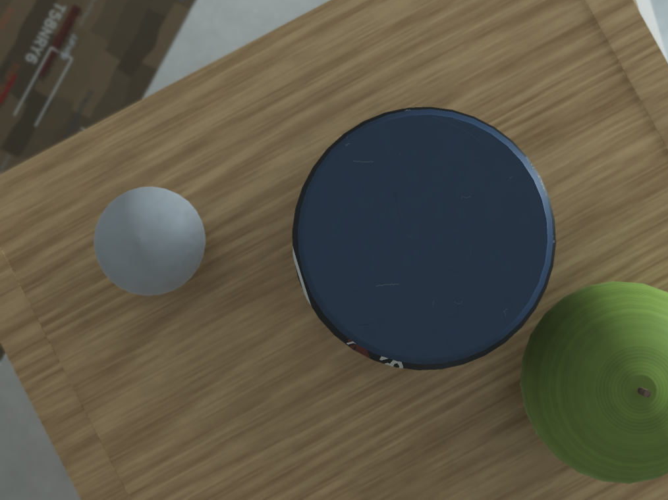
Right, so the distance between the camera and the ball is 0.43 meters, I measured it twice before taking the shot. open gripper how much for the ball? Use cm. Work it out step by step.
Depth = 43.0 cm, as given
Edges: (94, 241), (205, 241)
Apparent size = 205 - 94 = 111 px
Focal length ≈ 1120 px
Actual size = depth · apparent size / focal length = 43.0 · 111 / 1120 = 4.3 cm
